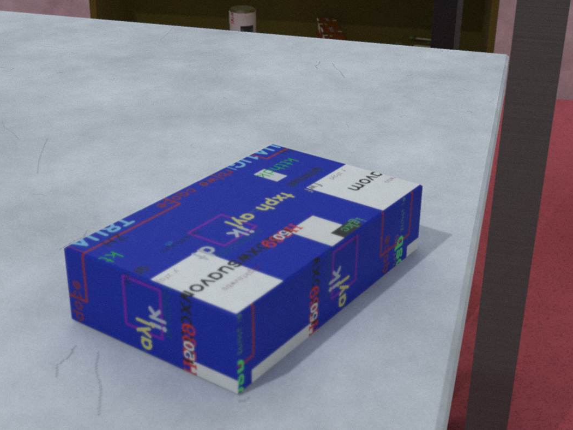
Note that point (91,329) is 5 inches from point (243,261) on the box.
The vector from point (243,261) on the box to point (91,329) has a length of 5 inches.
